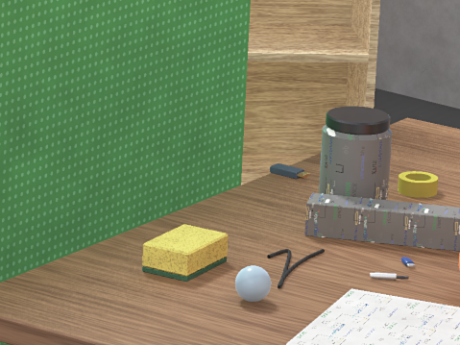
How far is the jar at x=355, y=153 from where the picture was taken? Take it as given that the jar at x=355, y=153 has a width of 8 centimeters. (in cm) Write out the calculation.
Actual span = 8.0 cm (your figure)
Edge pixels: (321, 149), (390, 154)
Apparent span = sqrt((390 - 321)**2 + (154 - 149)**2) = 69 px
Focal length ~ 3280 px
Distance from the camera = focal length * actual span / apparent span = 3280 * 8.0 / 69 = 380.3 cm
